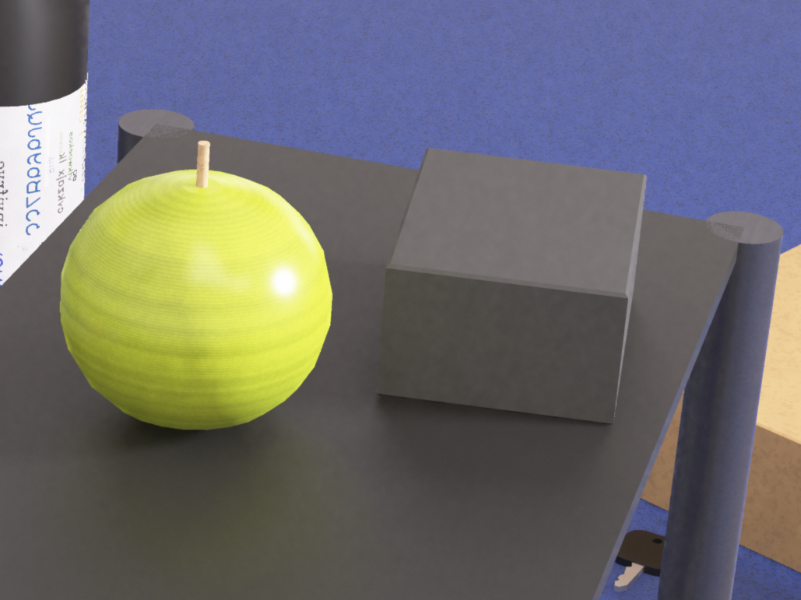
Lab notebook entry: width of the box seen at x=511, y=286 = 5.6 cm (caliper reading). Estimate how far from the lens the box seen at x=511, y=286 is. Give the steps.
Real span = 5.6 cm (from the question)
Opposite edges: (386, 269), (631, 300)
Span in the image = √((631 − 386)² + (300 − 269)²) = 247 px
Focal length ≈ 2920 px
Depth = focal length × real span ÷ span in the image = 2920 × 5.6 ÷ 247 = 66.2 cm
